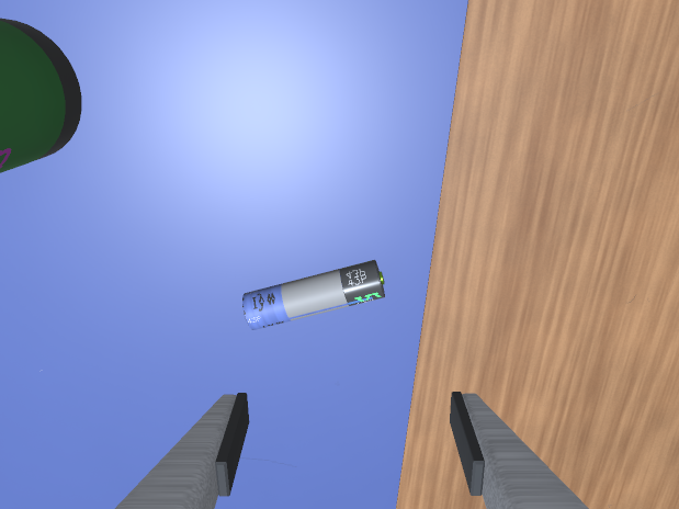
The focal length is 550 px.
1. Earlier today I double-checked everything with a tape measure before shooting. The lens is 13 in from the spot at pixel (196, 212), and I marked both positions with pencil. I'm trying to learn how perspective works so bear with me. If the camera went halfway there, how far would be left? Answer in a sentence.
That comes to 6.5 in.
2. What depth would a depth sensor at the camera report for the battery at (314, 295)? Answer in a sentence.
The battery at (314, 295) is at a depth of 12.7 in.
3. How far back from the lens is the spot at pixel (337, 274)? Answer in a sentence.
The spot at pixel (337, 274) sits 12.8 in from the camera.
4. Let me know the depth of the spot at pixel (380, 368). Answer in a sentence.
The depth at the spot at pixel (380, 368) is 14.4 in.
